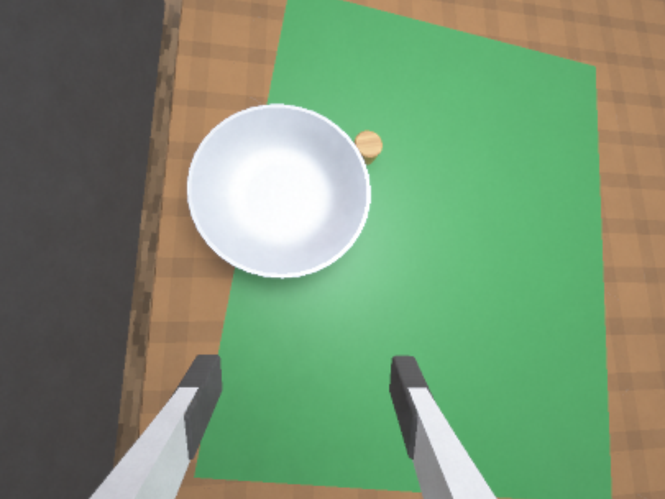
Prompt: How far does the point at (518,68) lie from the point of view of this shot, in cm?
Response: 37.5 cm

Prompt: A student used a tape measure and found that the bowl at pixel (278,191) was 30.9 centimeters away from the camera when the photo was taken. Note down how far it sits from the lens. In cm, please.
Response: 30.9 cm

